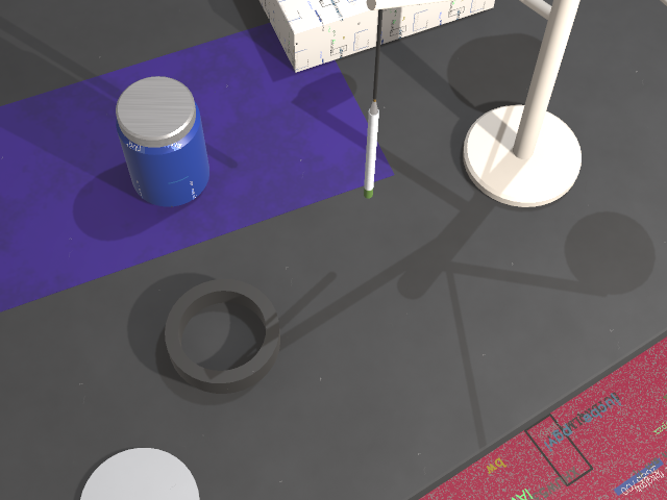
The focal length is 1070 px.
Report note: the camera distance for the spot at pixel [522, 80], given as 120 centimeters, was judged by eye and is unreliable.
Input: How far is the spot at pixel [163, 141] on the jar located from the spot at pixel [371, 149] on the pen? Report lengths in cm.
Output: 19 centimeters
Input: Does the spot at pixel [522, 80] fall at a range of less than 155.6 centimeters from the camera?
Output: yes
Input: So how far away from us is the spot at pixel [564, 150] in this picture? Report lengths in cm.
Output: 102.8 centimeters
